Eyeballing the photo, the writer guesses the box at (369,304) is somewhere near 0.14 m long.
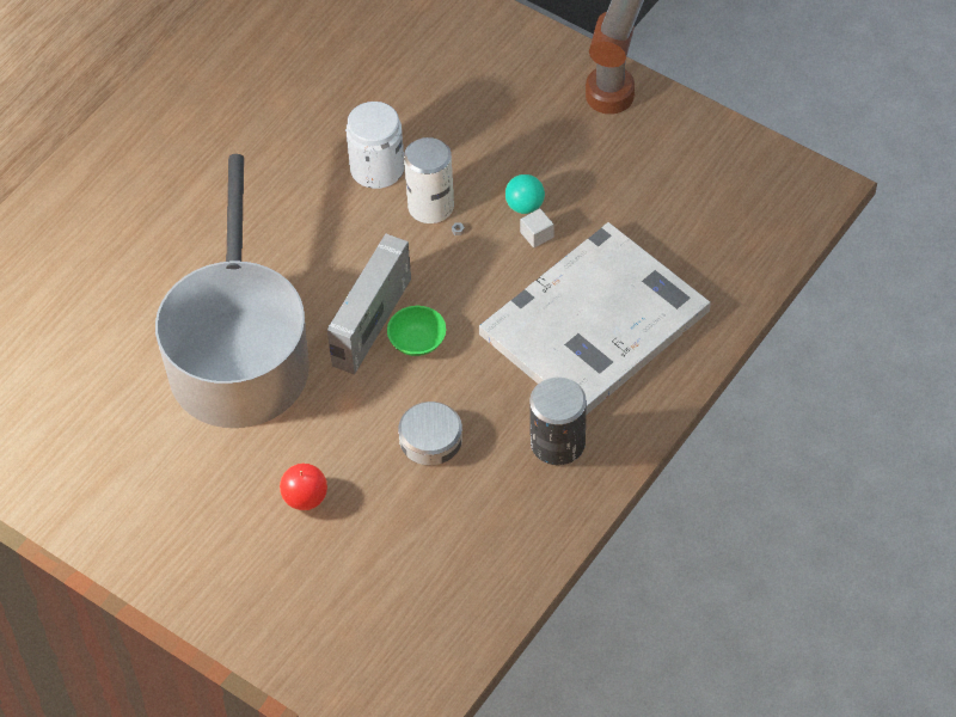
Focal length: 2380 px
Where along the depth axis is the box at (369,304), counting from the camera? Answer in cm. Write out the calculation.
Real span ≈ 19.9 cm
Edge pixels: (332, 366), (406, 241)
Span in the image = √((406 − 332)² + (366 − 241)²) = 145 px
Distance = focal length × real span / span in the image = 2380 × 19.9 / 145 = 326.6 cm
